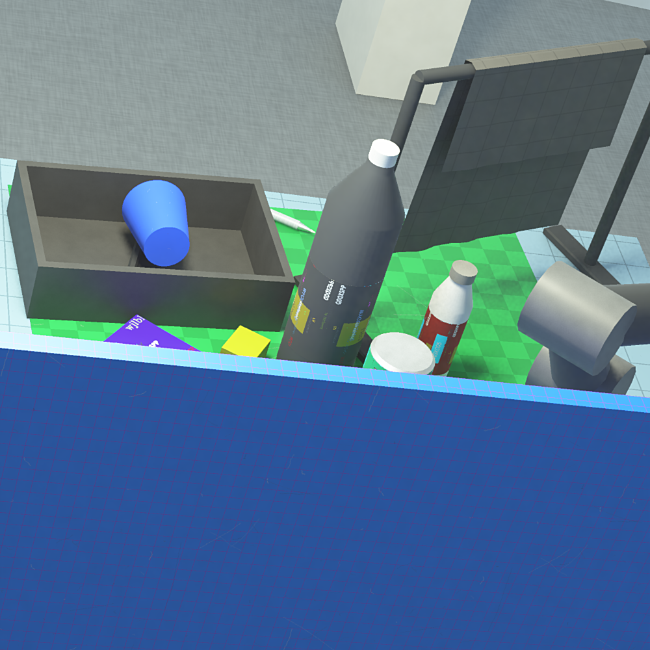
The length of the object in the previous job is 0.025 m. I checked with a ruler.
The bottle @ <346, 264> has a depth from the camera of 2.3 m.
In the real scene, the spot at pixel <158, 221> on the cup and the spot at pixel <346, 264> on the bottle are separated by 0.26 m, point to point.
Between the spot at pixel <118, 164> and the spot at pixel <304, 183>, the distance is 0.36 m.
